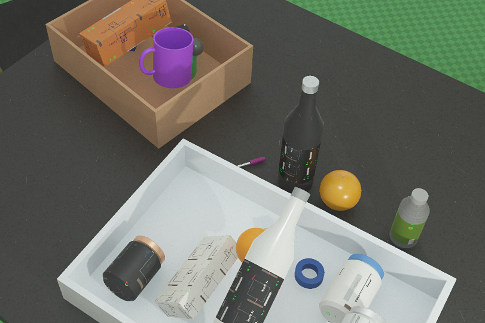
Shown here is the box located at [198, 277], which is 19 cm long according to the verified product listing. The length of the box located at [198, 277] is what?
19 cm
